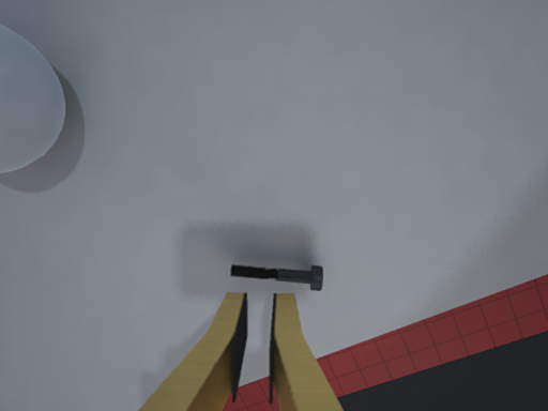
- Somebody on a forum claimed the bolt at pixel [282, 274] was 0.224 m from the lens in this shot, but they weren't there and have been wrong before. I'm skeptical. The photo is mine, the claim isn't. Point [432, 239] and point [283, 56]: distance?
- Close to 0.103 m.
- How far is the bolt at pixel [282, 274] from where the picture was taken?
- Its depth is about 0.16 m.
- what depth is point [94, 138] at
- Roughly 0.16 m from the viewpoint.
